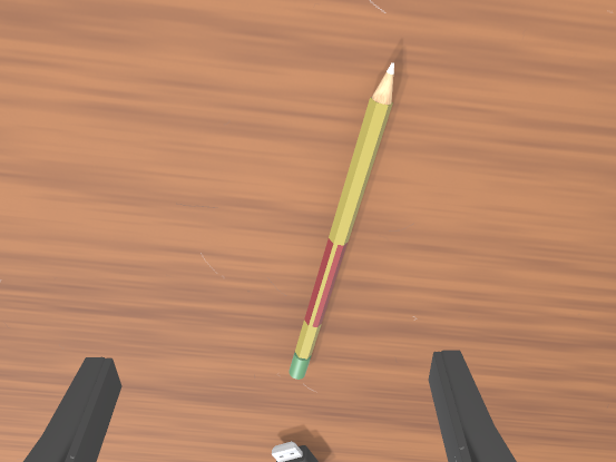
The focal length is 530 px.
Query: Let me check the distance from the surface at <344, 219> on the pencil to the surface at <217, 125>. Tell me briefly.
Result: About 5.6 cm, straight-line.
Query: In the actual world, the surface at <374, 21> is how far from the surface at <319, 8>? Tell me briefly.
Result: The distance is about 1.7 cm.
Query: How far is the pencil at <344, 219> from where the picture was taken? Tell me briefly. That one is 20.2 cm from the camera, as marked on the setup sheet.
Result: 20.2 cm from the camera.
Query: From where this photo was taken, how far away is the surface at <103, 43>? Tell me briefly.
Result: The depth is 17.5 cm.
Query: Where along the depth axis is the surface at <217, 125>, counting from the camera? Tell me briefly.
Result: That's 19 cm.
